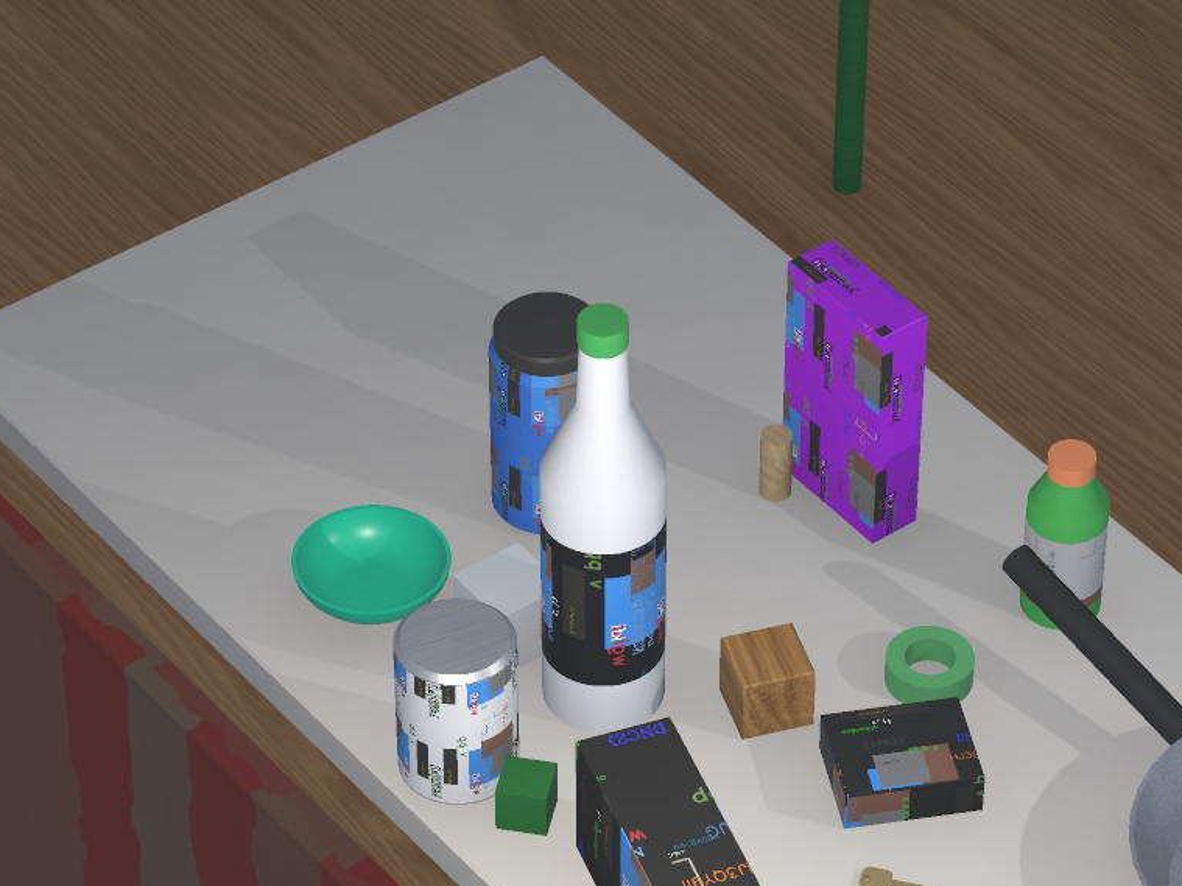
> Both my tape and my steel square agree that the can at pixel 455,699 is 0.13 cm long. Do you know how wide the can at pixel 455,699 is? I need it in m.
0.07 m
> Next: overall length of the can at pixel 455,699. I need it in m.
0.13 cm can't be right. It looks like about 0.13 m.
